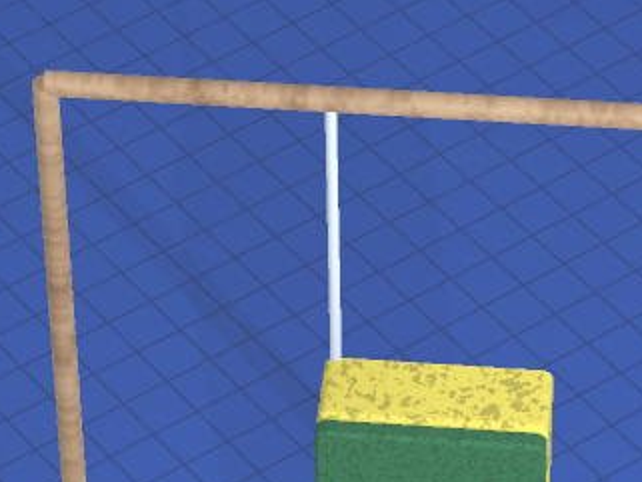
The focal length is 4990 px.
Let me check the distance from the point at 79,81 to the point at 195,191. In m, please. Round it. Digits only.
0.5
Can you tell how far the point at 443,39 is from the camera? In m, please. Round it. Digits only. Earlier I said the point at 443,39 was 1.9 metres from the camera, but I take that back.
1.8
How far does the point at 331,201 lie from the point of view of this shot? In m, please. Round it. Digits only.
1.2
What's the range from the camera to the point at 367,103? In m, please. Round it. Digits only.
1.2
